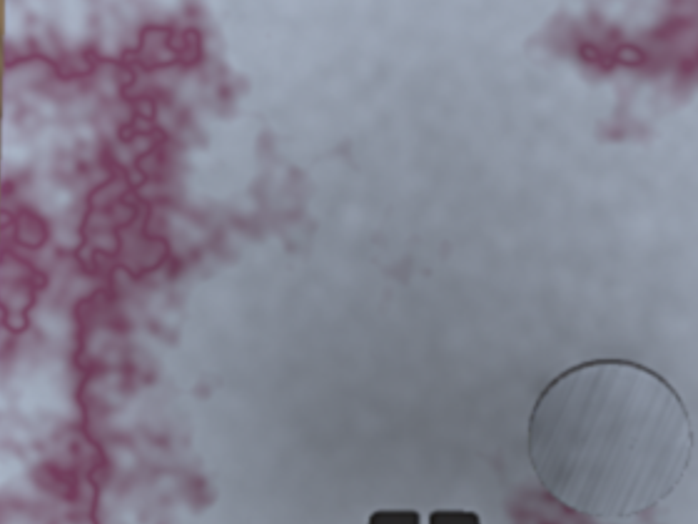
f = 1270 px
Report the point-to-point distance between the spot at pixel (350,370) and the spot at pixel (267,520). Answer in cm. 2.4cm
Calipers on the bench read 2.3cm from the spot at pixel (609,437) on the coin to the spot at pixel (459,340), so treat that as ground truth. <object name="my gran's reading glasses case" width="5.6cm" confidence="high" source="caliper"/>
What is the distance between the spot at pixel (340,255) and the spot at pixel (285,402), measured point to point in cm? 2.1cm
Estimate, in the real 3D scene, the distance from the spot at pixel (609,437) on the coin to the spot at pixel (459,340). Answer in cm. 2.3cm
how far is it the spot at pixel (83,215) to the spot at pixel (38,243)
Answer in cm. 0.7cm
